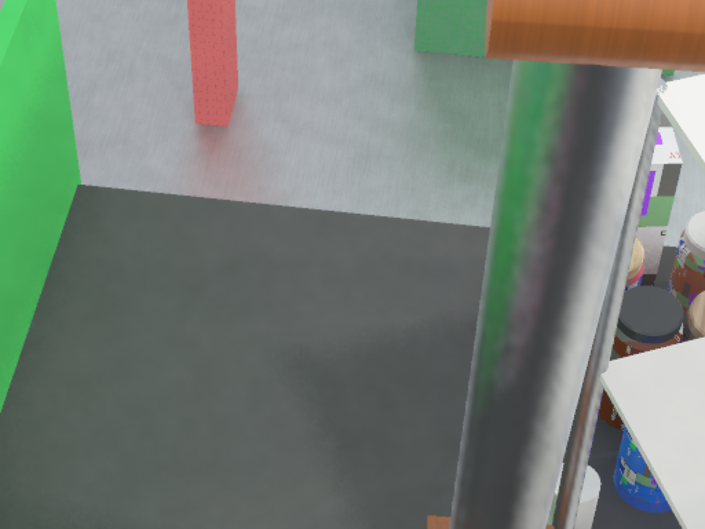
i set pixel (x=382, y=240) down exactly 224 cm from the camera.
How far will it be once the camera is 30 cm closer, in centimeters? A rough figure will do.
That would be 194 cm.
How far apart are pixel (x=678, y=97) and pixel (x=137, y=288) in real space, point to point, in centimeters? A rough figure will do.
I get 99 cm.
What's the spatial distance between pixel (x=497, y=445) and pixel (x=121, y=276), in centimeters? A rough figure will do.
Straight line: 94 cm.
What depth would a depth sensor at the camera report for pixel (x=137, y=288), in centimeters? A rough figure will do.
The camera is 217 cm from pixel (x=137, y=288).
